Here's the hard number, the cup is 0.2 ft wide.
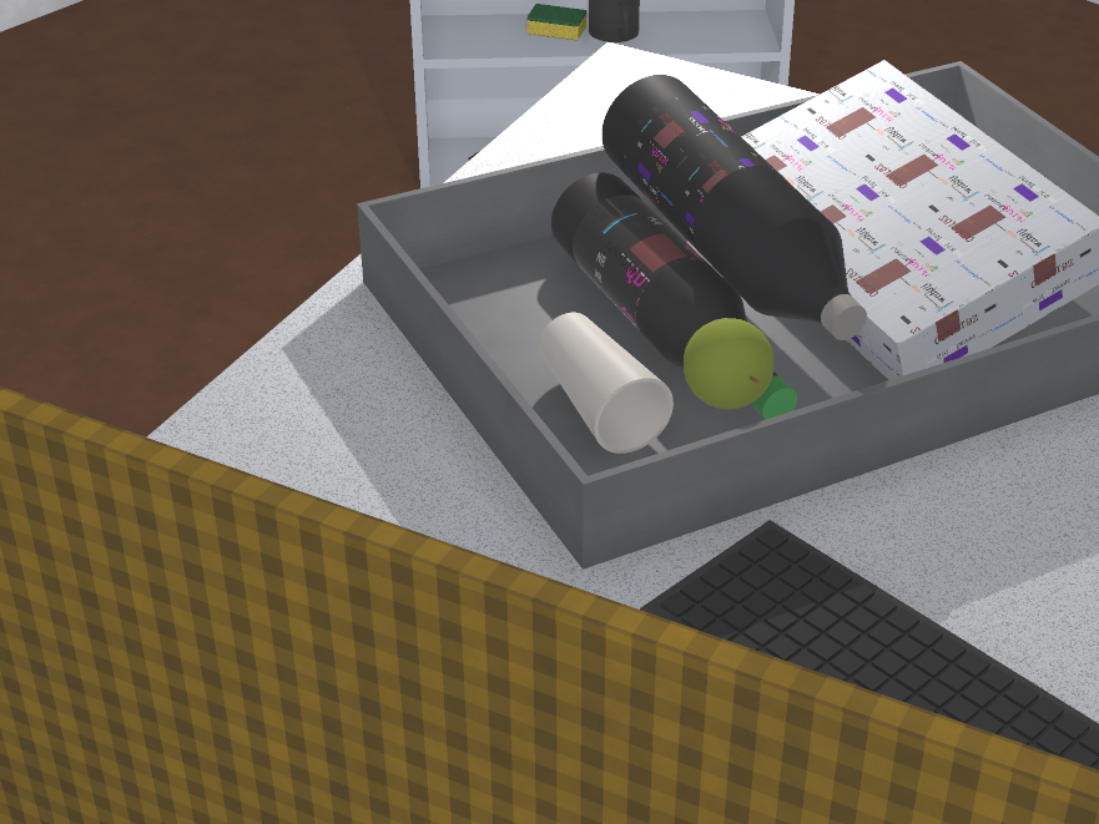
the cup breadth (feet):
0.2
